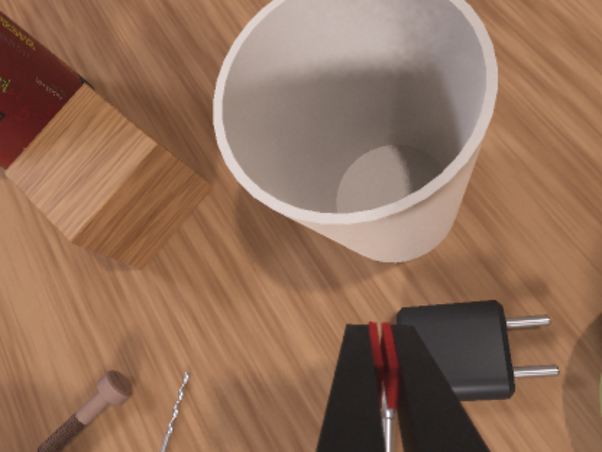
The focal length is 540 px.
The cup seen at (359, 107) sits 228 millimetres from the camera.
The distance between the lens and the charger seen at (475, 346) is 206 millimetres.
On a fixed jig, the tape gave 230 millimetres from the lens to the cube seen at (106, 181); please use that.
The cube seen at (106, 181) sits 230 millimetres from the camera.
